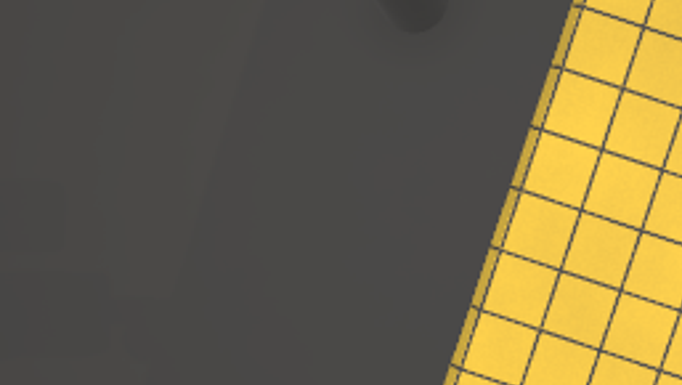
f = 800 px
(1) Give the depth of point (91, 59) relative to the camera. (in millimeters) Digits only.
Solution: 1157
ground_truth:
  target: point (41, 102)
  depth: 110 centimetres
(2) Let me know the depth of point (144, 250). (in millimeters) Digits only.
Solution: 1070
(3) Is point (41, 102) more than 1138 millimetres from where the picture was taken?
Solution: no
